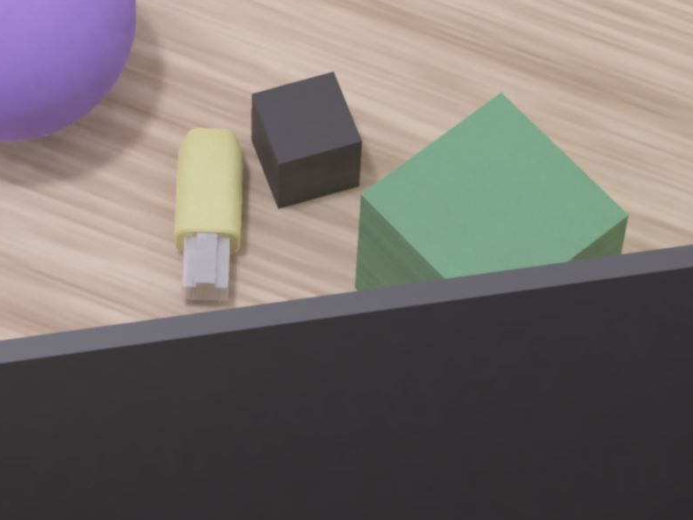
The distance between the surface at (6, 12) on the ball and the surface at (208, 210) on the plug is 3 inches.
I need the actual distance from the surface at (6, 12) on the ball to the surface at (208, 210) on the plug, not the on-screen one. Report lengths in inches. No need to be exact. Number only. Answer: 3
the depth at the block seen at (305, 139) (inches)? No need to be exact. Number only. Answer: 35
